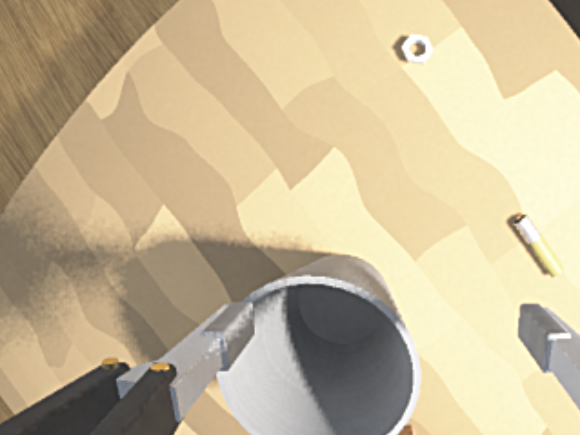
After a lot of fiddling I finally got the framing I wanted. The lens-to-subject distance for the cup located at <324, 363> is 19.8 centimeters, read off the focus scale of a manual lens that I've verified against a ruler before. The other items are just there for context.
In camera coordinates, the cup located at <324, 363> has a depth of 19.8 centimeters.
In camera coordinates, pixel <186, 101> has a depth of 22.1 centimeters.
